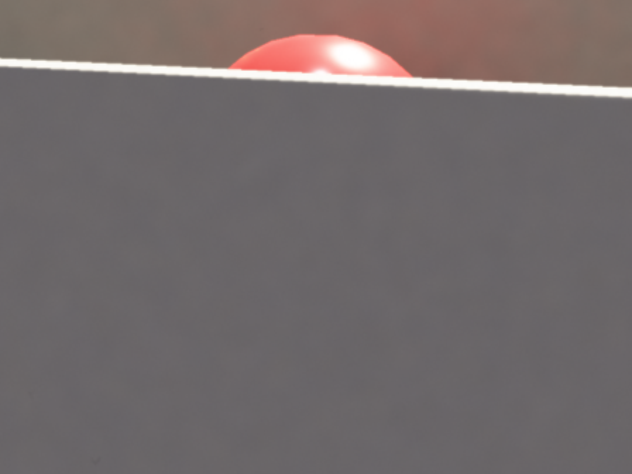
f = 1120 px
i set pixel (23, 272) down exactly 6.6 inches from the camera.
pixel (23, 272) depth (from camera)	6.6 inches
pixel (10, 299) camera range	6.7 inches
